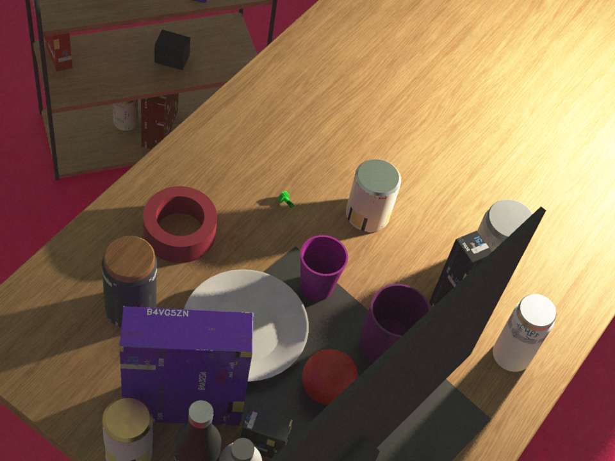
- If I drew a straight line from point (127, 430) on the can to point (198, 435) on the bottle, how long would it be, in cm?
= 12
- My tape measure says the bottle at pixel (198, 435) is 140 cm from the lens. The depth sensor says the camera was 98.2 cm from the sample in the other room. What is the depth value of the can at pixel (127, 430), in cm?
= 146.8
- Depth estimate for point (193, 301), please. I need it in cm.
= 170.4
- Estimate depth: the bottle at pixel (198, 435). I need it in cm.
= 140
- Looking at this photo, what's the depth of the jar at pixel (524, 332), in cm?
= 162.5
